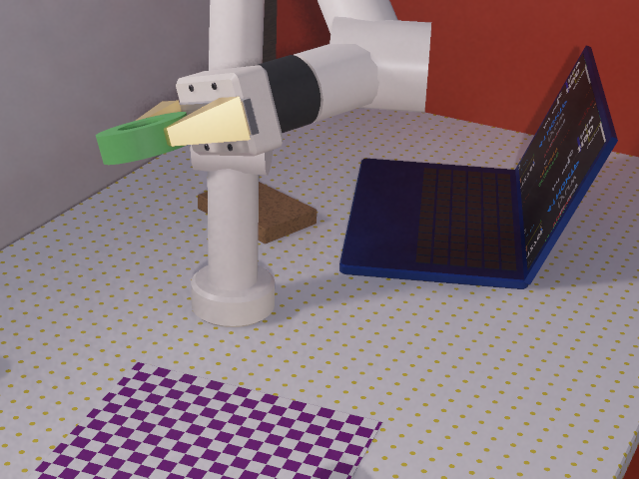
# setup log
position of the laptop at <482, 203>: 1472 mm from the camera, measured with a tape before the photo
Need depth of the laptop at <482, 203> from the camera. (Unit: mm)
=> 1472 mm
